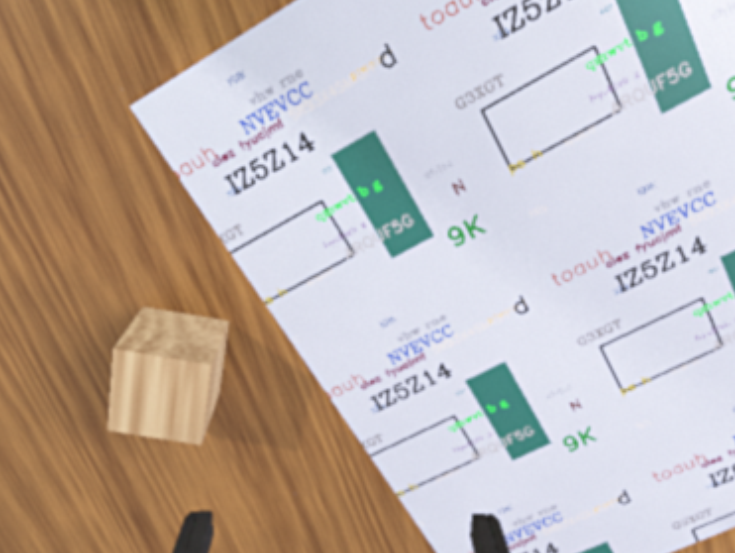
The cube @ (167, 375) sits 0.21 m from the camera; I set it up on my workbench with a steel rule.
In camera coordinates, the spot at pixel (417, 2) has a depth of 0.2 m.
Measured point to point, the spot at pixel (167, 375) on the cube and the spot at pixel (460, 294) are 0.11 m apart.
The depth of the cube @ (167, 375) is 0.21 m.
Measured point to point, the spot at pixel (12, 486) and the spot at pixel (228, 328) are 0.12 m apart.
